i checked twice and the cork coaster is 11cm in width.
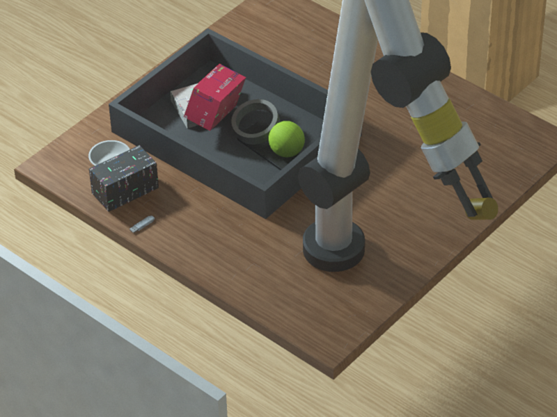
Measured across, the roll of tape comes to 9cm.
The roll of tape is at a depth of 382cm.
